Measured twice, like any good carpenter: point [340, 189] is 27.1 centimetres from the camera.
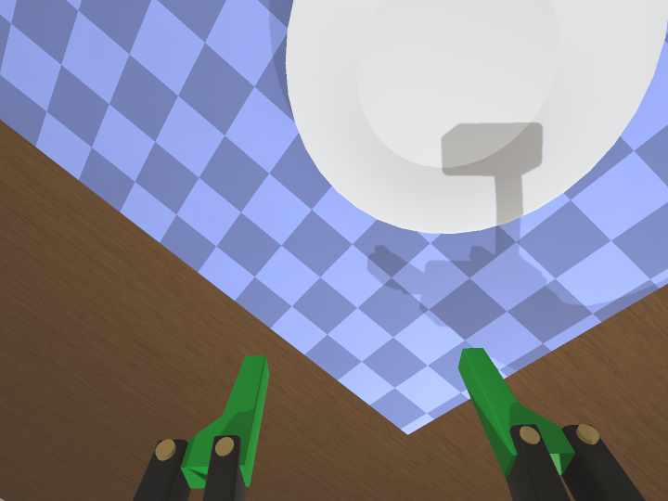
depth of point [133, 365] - 186.1 centimetres
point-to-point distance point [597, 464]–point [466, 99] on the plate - 23 centimetres
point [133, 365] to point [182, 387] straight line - 29.9 centimetres
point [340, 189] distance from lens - 27.1 centimetres
